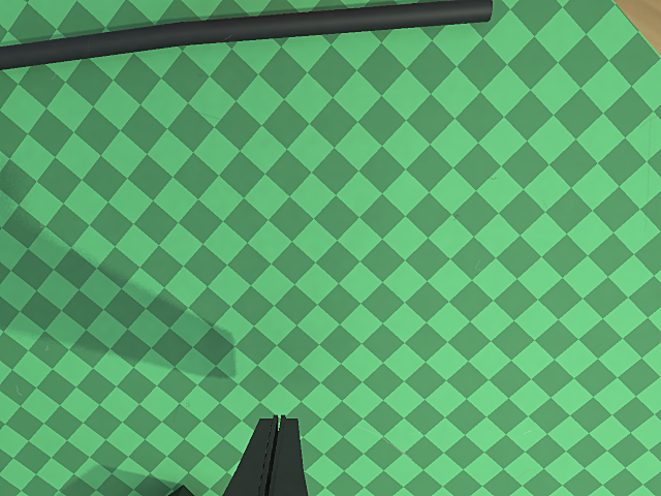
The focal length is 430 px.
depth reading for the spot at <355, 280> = 111 mm
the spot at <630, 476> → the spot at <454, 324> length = 70 mm
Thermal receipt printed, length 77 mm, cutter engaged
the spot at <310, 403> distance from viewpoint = 120 mm
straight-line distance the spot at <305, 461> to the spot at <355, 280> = 56 mm
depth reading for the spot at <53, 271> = 113 mm
